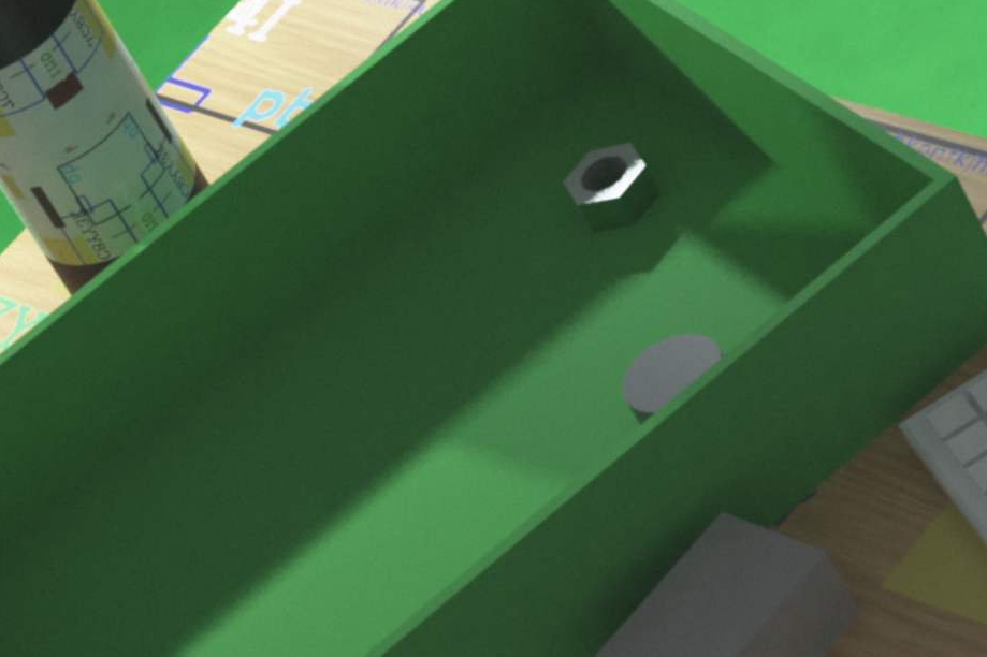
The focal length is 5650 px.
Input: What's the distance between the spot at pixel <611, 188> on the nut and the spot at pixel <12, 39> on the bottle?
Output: About 0.25 metres.
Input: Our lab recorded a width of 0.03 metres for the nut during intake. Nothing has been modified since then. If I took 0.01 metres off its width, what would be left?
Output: 0.02 metres.
